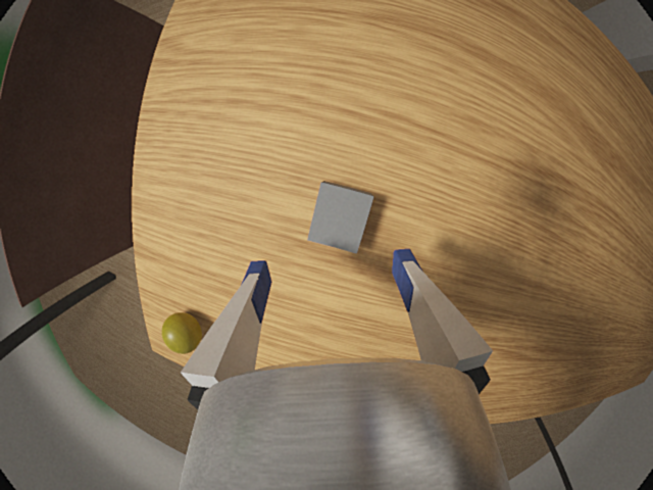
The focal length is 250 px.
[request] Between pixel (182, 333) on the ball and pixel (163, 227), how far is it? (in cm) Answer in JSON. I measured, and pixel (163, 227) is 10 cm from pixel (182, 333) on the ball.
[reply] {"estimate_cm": 10}
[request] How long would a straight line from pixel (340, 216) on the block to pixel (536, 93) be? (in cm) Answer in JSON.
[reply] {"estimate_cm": 19.7}
